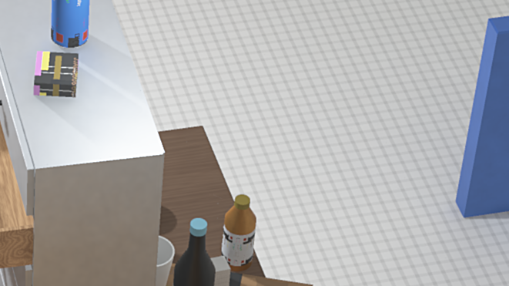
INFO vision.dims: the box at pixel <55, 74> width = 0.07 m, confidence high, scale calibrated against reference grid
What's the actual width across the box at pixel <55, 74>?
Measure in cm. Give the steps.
Physical size = 7.0 cm, as given
No estimate is needed, so the answer is 7.0 cm.
